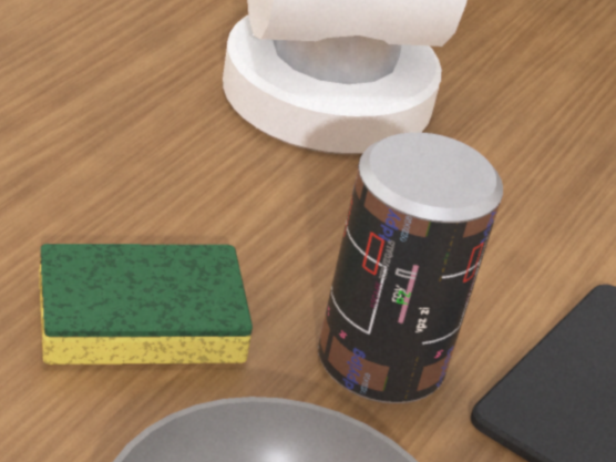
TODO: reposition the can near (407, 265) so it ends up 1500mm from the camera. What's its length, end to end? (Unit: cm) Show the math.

Depth ≈ 64.2 cm
Edges: (362, 396), (444, 136)
Apparent size = √((444 − 362)² + (396 − 136)²) = 273 px
Focal length ≈ 1340 px
Real size = depth × apparent size ÷ focal length = 64.2 × 273 ÷ 1340 = 13.1 cm
